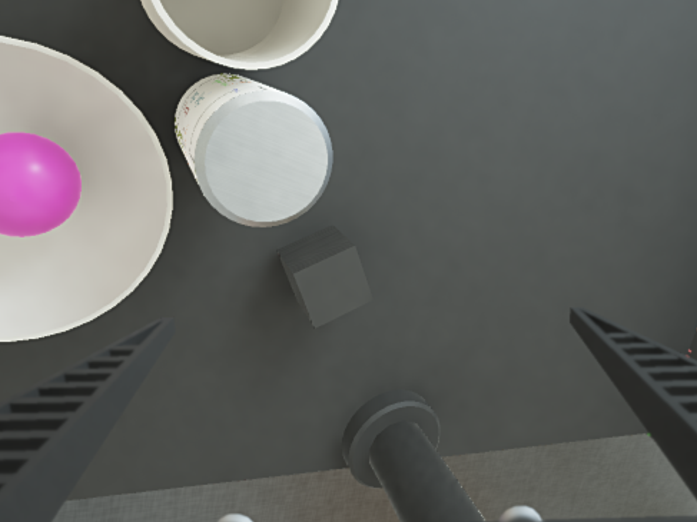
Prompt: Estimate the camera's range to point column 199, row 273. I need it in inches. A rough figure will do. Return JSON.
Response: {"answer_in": 16}

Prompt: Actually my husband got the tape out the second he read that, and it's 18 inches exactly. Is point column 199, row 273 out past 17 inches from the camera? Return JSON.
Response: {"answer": true}

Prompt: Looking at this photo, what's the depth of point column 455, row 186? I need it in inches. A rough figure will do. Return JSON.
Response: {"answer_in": 20}

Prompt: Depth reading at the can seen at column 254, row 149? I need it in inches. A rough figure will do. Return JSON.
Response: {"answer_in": 12}

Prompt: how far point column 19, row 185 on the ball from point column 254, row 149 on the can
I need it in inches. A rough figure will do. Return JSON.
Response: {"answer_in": 6}

